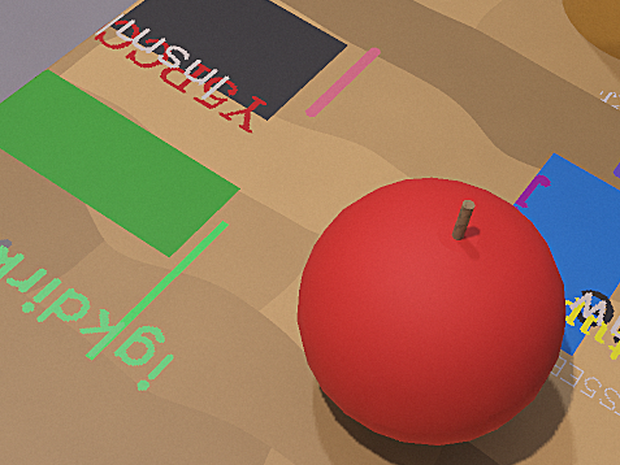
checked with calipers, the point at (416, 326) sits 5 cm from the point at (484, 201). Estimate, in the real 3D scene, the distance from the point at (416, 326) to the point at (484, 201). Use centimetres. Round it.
5

